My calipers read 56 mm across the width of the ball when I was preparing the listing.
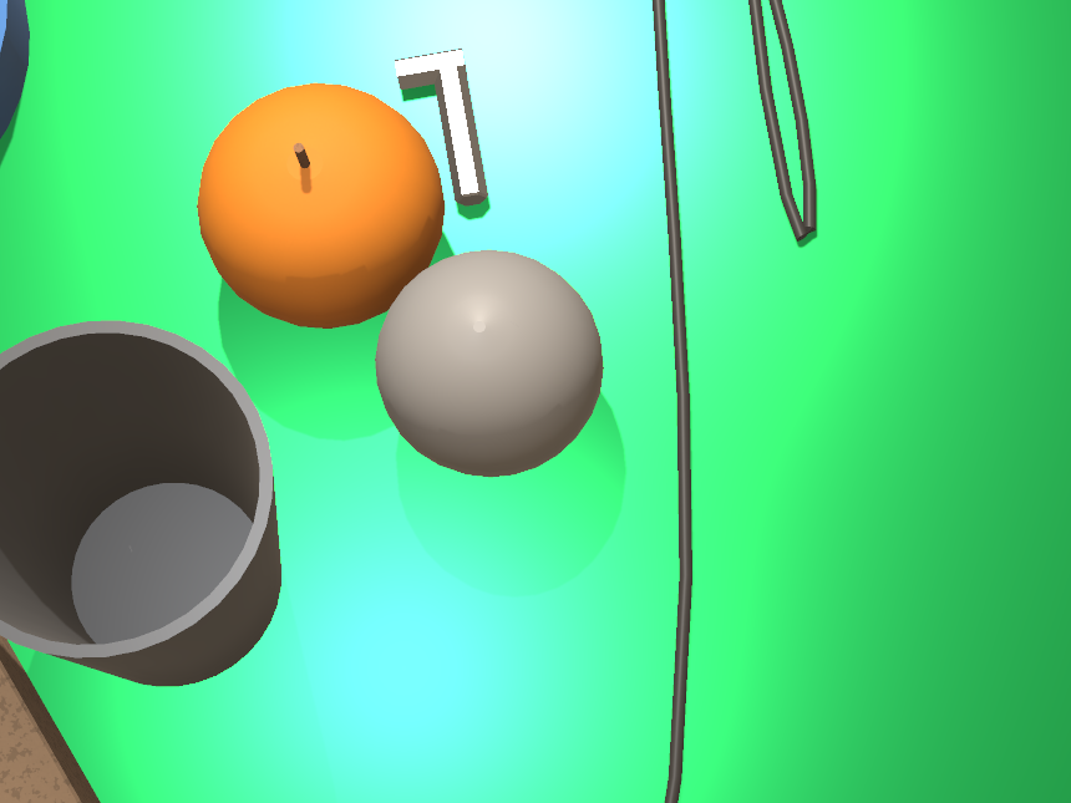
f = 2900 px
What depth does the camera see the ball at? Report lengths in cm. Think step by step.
Real span ~ 5.6 cm (as stated)
Endpoints: (409, 283), (570, 444)
Span in pixels = sqrt((570 - 409)**2 + (444 - 283)**2) = 228 px
Depth = focal length * real span / span in pixels = 2900 * 5.6 / 228 = 71.2 cm
